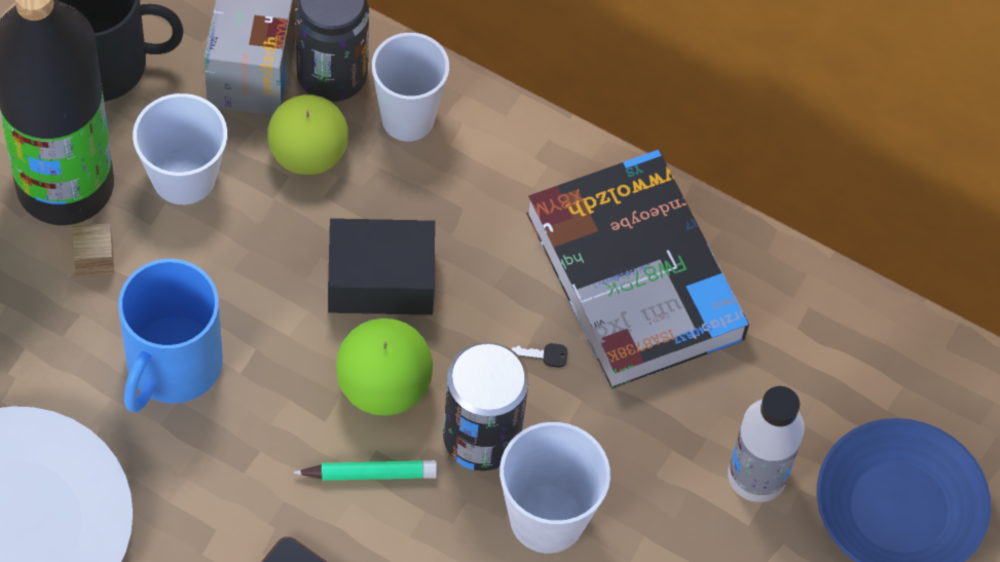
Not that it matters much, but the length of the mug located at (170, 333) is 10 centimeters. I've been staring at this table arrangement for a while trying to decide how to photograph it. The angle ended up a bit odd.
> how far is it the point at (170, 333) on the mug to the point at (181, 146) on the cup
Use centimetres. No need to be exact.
15 centimeters
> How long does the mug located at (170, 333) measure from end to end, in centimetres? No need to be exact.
10 centimeters
